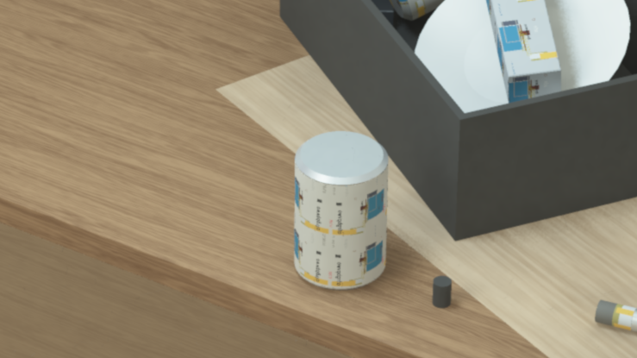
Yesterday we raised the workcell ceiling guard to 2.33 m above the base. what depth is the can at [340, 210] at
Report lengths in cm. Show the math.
Physical size ≈ 7.3 cm
Endpoints: (295, 210), (386, 211)
Size in pixels = √((386 − 295)² + (211 − 210)²) = 91 px
Focal length ≈ 3180 px
Distance = focal length × physical size ÷ size in pixels = 3180 × 7.3 ÷ 91 = 255.1 cm
